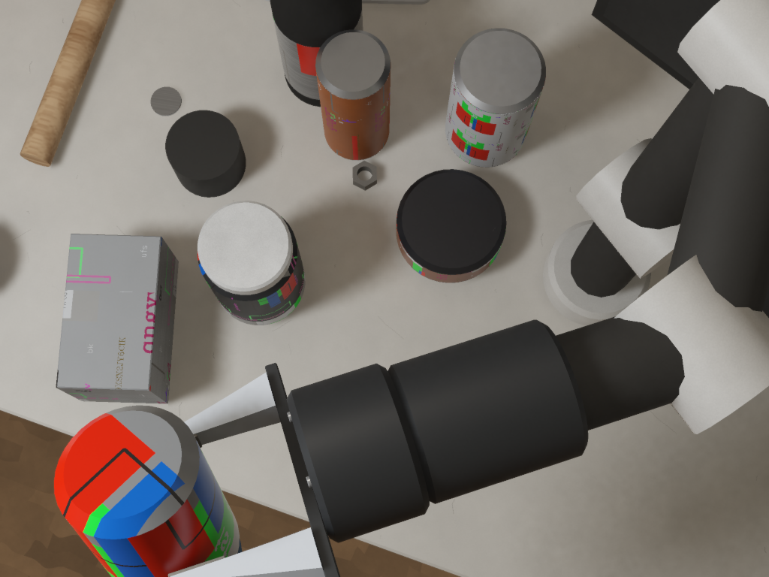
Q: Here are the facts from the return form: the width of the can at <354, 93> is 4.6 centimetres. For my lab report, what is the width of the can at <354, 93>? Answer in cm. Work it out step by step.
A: Actual span ≈ 4.6 cm (from the question)
There's nothing to calculate: the width is 4.6 cm.
